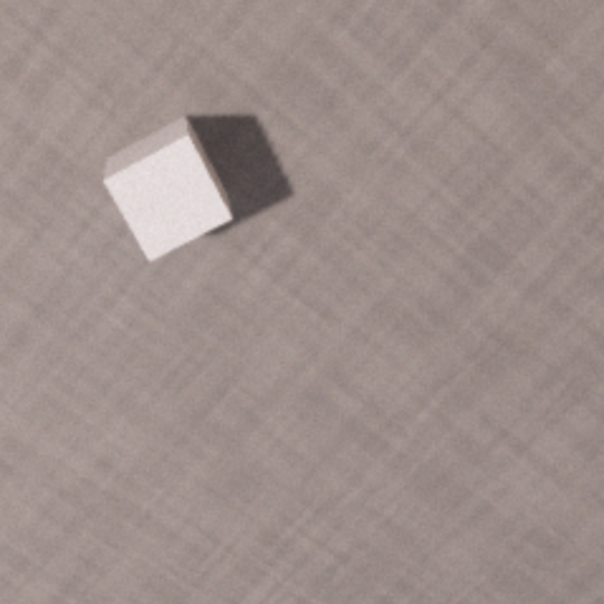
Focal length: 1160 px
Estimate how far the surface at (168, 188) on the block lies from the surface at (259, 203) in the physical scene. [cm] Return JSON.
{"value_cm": 4.5}
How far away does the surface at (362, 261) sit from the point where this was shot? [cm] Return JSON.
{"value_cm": 41.5}
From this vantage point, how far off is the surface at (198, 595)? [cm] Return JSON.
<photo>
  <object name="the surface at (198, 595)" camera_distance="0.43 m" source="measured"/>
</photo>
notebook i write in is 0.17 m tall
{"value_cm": 43}
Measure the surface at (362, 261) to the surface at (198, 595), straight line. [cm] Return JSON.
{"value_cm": 14.2}
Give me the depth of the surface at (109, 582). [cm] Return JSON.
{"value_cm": 42.4}
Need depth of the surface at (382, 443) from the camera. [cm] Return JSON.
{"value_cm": 41.6}
